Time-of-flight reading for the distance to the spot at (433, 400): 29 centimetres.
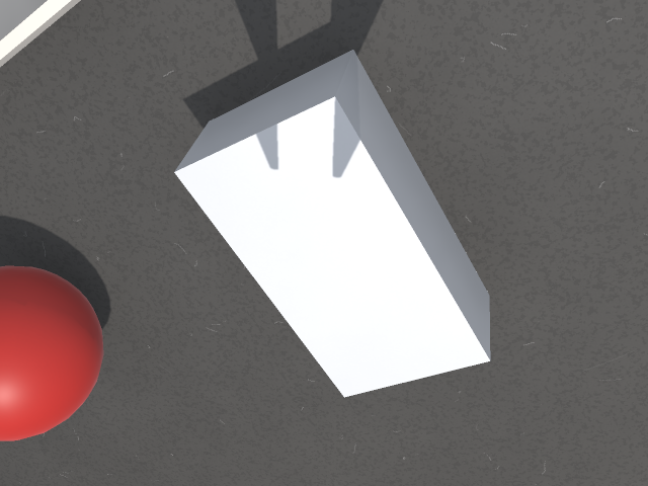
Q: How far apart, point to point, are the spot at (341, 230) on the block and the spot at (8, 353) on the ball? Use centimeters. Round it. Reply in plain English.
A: 13 centimetres
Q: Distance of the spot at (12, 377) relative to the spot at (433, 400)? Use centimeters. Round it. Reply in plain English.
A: Straight line: 16 centimetres.
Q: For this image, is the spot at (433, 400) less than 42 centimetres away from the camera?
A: Yep.
